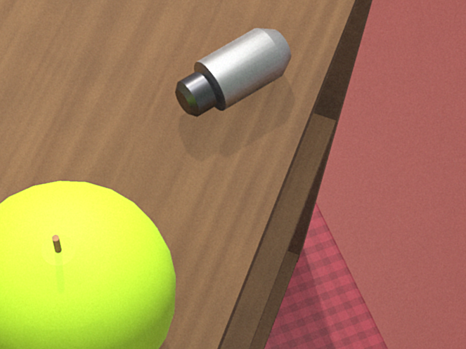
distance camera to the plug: 46.6 cm.
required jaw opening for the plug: 2.3 cm.
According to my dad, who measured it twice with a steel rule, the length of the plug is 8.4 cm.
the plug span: 8.4 cm.
